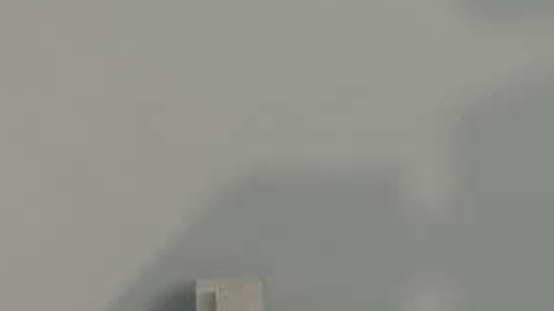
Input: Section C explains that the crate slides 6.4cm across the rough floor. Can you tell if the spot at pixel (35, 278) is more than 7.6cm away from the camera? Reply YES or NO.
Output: YES
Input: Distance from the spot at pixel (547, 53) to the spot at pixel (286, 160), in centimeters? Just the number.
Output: 5.2
